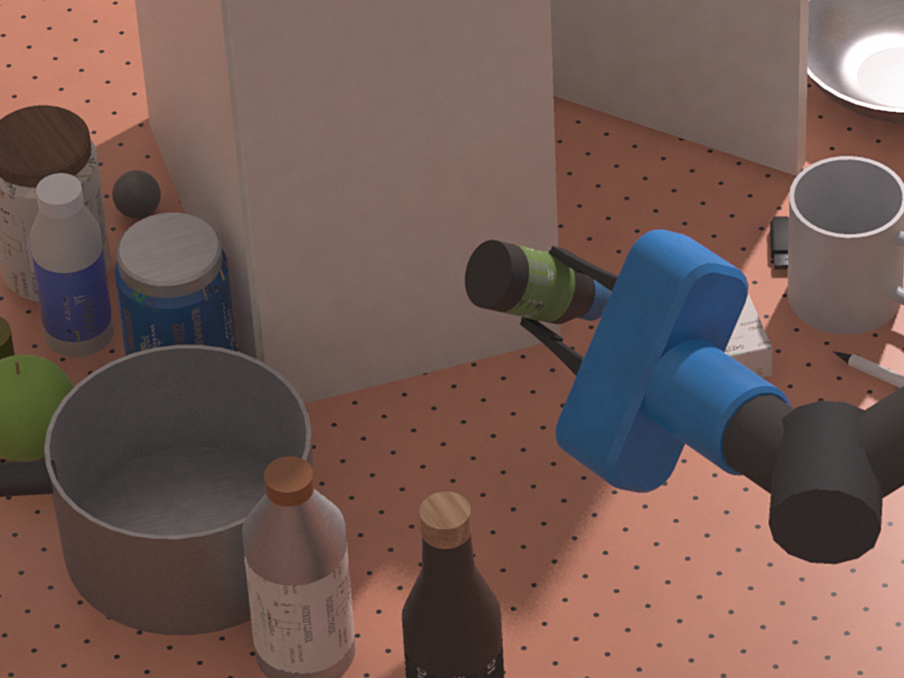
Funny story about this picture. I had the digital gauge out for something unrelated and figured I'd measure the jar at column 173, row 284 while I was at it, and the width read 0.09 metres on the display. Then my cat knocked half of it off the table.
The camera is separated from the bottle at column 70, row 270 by 3.68 metres.
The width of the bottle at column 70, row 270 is 0.06 metres.
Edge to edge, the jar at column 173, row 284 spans 0.09 metres.
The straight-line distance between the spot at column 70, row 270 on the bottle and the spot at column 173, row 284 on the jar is 0.13 metres.
